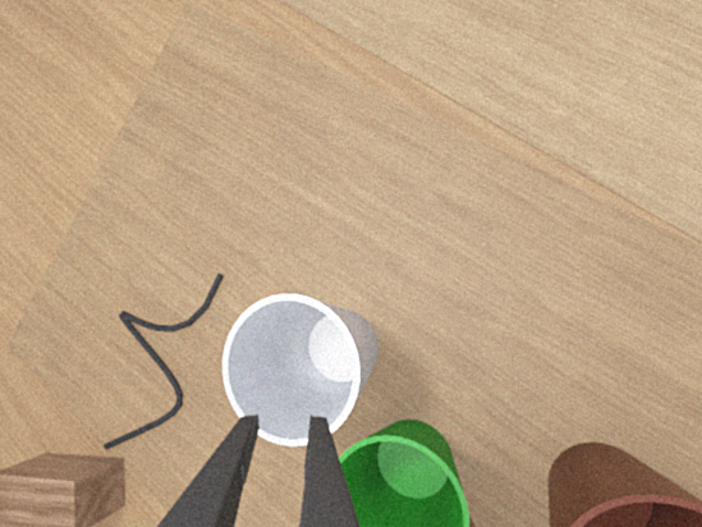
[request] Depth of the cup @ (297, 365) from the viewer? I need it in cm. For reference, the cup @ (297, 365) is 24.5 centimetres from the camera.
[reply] 24.5 centimetres
